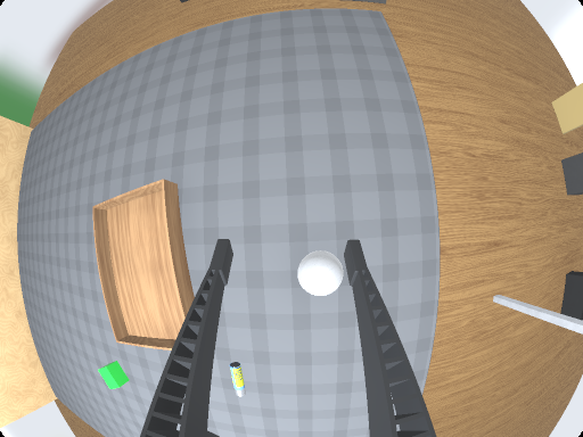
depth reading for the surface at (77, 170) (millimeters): 291
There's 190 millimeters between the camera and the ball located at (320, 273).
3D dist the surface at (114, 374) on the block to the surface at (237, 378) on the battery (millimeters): 244
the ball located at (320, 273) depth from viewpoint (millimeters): 190
